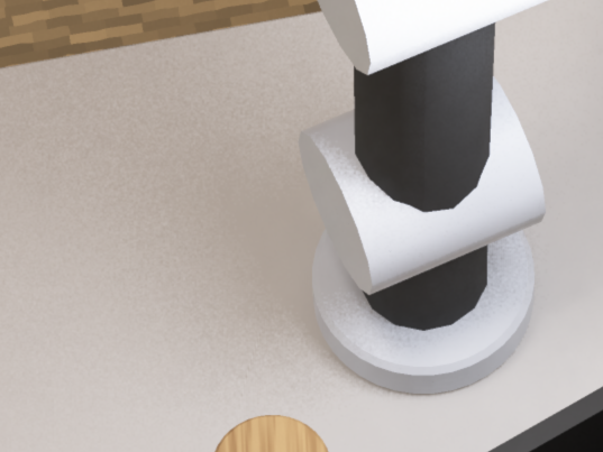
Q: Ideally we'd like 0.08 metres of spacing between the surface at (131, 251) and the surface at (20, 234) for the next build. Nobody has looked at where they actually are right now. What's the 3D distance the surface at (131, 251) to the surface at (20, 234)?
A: Estimated: 0.07 metres.
